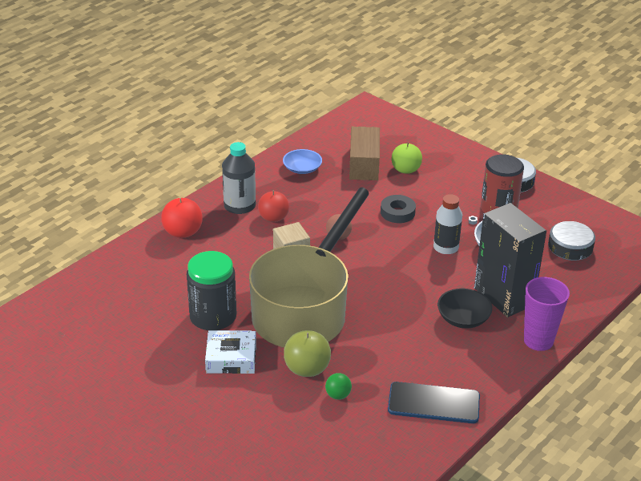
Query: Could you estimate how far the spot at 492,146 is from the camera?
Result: 11.8 feet
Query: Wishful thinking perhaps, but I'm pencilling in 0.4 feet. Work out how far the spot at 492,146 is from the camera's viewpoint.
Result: 11.8 feet
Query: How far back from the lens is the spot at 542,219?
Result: 7.5 feet
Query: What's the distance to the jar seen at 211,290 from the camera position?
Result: 6.4 feet
